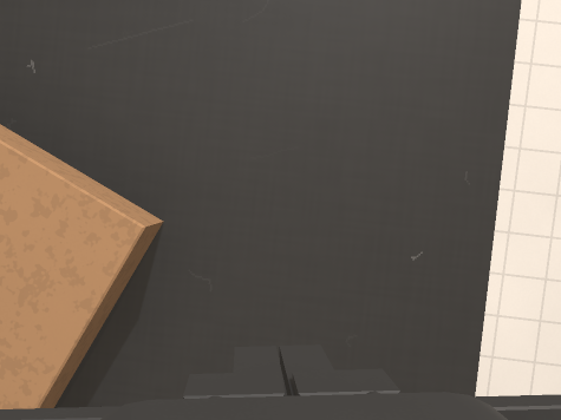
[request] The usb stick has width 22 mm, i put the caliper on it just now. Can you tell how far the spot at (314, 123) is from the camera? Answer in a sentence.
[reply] I'd say 185 mm.
